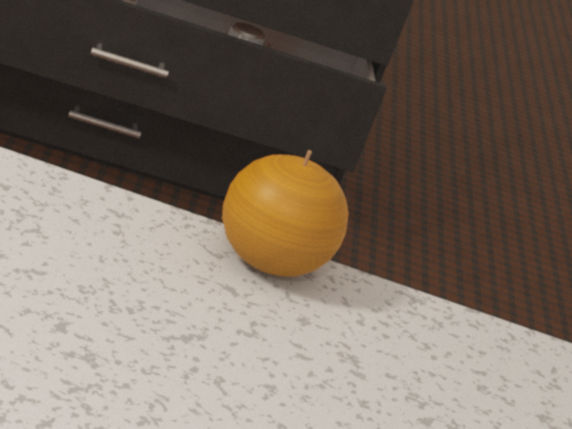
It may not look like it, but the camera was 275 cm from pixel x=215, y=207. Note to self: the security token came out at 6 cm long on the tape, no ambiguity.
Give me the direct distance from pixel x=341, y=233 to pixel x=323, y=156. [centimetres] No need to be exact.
150
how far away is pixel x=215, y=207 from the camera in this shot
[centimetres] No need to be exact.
275
